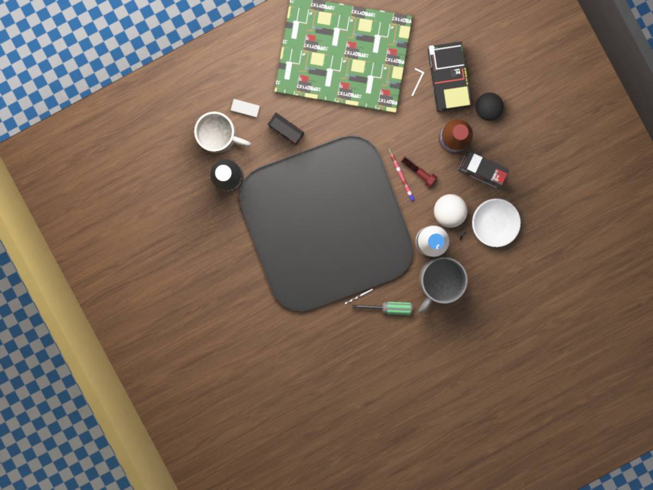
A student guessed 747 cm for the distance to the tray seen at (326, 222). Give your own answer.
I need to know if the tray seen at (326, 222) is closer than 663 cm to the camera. Yes
